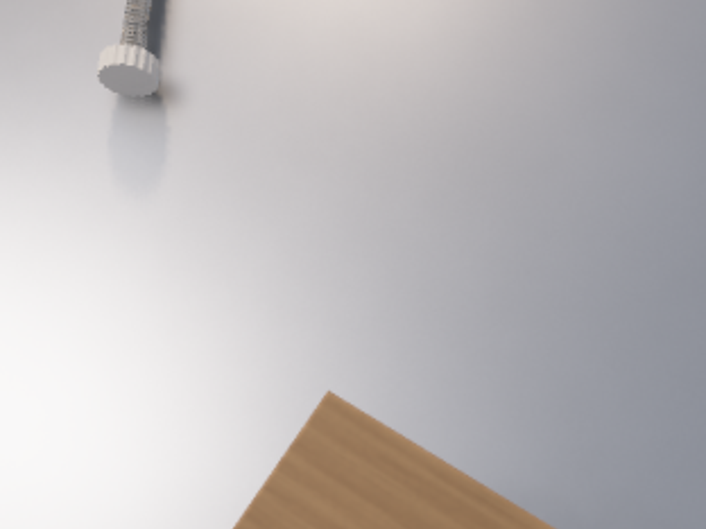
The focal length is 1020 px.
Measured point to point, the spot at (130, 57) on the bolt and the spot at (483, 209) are 0.08 metres apart.
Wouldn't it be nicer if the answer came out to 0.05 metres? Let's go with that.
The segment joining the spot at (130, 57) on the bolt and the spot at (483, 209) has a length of 0.08 metres.
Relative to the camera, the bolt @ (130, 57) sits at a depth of 0.21 metres.
